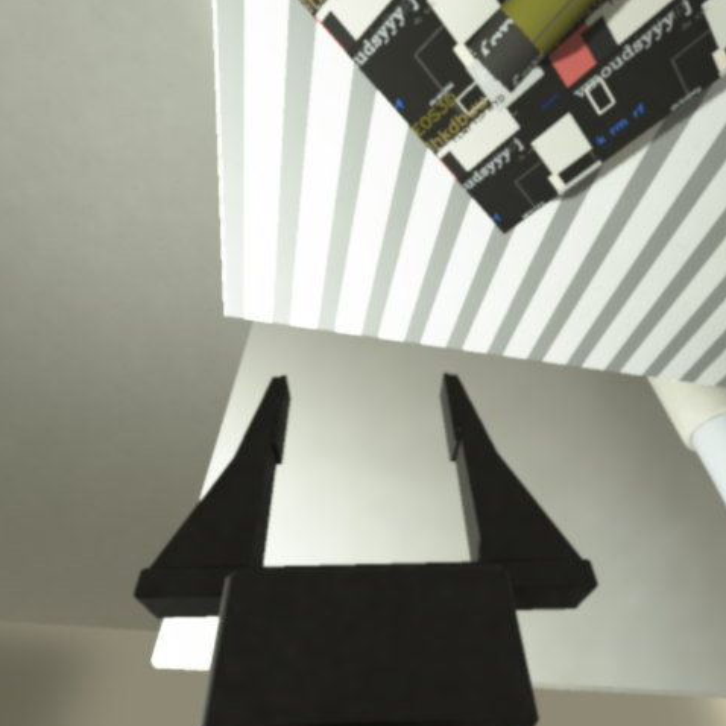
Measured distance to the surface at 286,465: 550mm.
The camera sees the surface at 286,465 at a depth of 550mm.
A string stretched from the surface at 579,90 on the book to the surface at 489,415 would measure 458mm.
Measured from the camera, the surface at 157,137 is 1132mm away.
